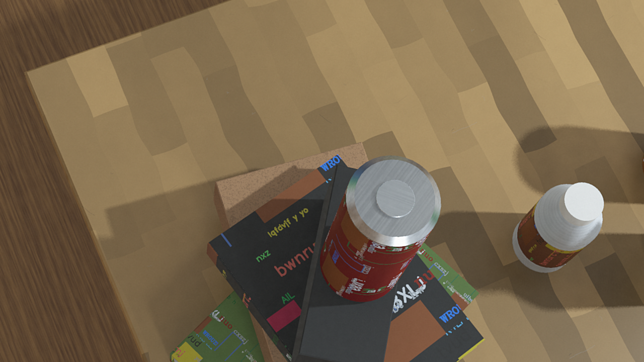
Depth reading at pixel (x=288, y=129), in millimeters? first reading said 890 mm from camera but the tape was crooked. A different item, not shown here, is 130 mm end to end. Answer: 988 mm
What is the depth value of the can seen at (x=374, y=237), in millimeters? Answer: 642 mm
